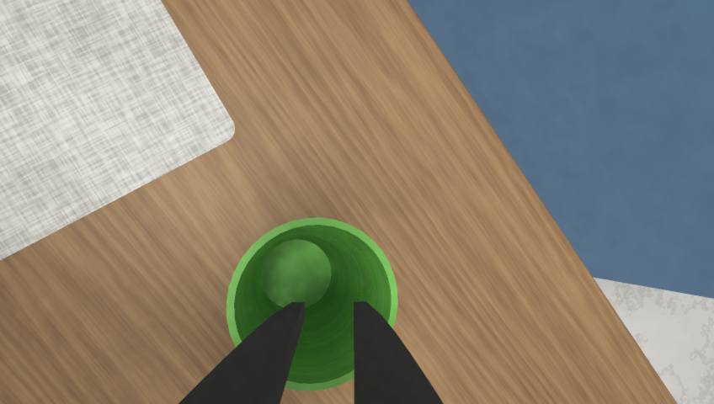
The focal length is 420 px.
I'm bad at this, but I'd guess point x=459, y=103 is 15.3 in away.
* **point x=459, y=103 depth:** 11.8 in
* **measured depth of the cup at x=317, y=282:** 10.5 in
